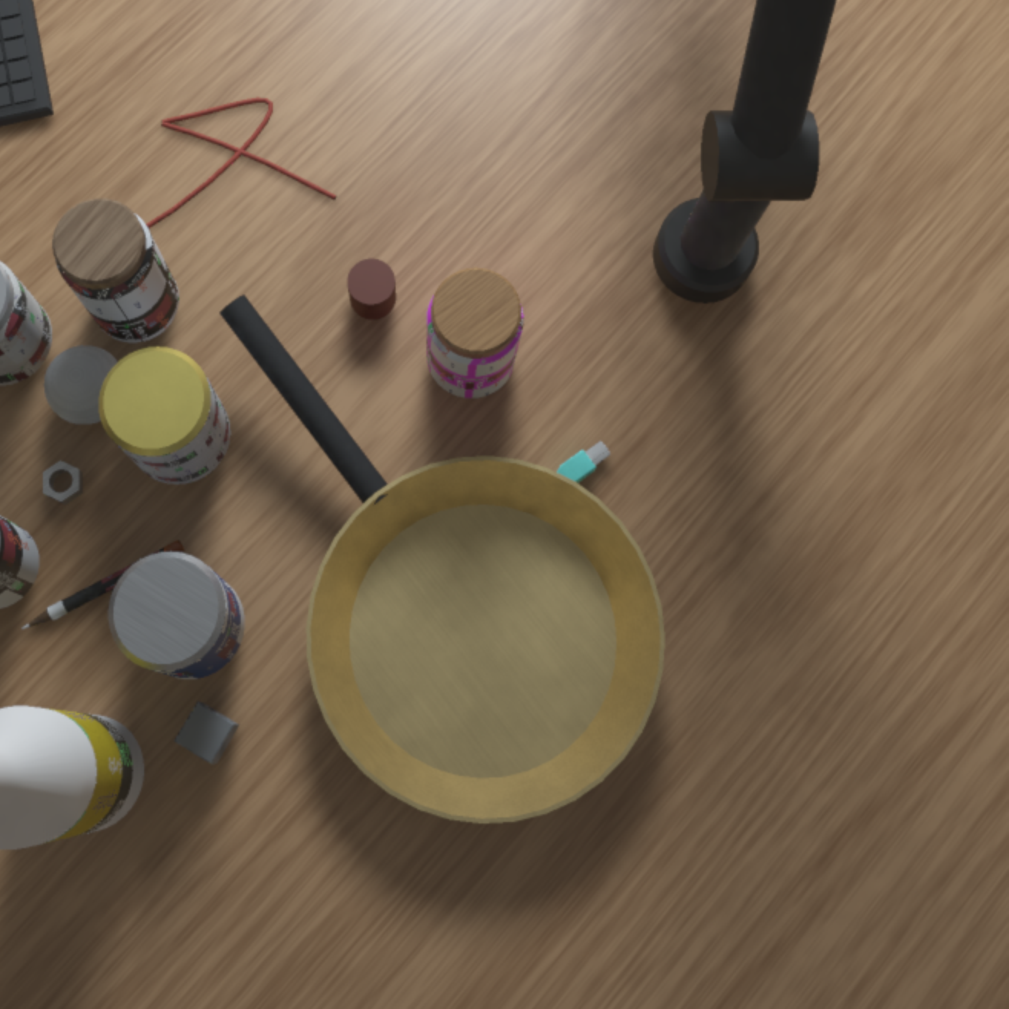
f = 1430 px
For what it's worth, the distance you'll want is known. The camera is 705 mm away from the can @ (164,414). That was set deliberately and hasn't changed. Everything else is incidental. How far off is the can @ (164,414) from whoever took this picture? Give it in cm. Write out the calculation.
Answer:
Depth = 70.5 cm (your figure)
So the depth is 70.5 cm.
